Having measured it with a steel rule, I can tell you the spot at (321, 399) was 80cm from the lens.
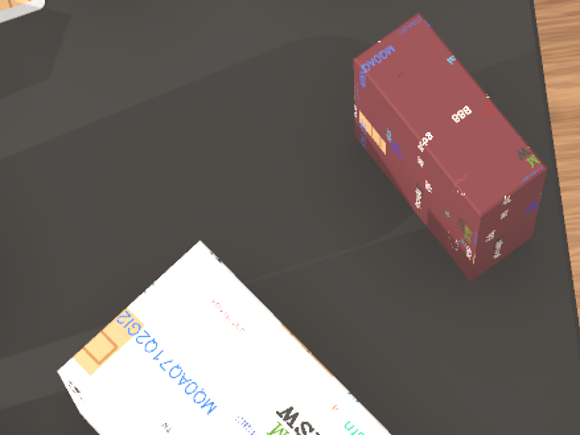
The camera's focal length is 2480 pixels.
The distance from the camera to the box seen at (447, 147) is 81cm.
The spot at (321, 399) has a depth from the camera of 80cm.
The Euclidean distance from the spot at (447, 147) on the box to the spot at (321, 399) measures 9cm.
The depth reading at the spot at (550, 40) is 185cm.
